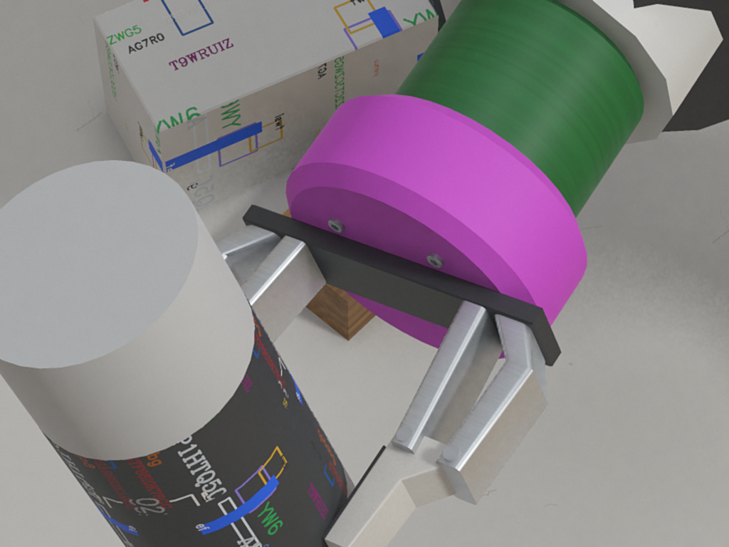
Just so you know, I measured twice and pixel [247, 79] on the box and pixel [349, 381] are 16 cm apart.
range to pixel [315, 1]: 135 cm
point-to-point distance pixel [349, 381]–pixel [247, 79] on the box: 16 cm
